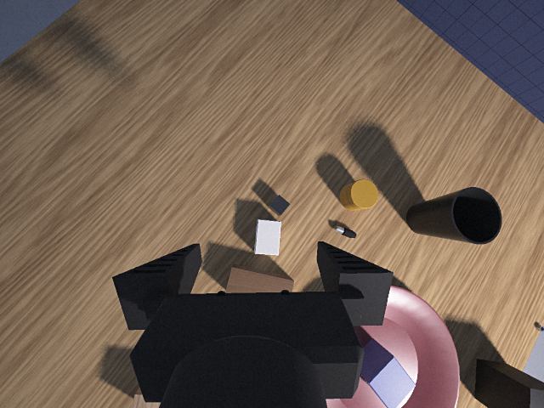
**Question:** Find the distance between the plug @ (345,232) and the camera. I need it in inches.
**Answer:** Roughly 13.4 inches.

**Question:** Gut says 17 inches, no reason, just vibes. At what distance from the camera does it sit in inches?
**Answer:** Around 13.4 inches.

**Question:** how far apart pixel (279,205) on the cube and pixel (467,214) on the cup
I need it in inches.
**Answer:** Straight line: 11.5 inches.

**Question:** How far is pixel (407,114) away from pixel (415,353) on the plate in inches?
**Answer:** Around 16.4 inches, point to point.

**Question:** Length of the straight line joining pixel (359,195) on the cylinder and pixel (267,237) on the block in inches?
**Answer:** Around 6.1 inches.

